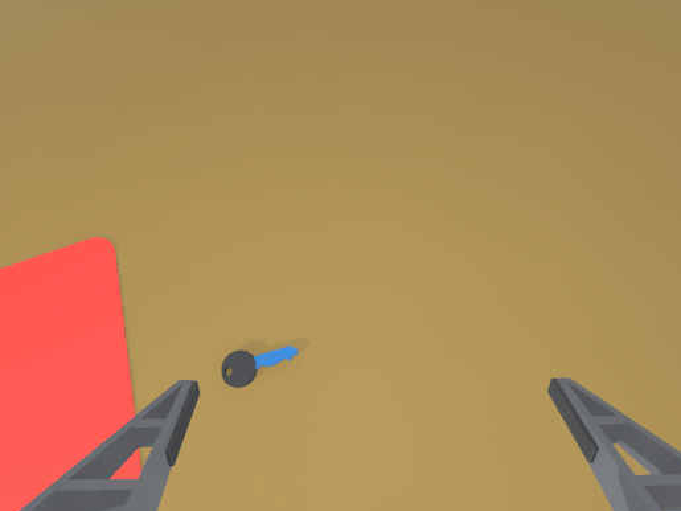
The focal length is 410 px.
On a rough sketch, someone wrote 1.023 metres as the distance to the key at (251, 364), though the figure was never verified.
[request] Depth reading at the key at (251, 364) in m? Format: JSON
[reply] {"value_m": 0.218}
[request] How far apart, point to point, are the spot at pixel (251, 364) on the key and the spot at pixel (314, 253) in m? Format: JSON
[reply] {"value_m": 0.069}
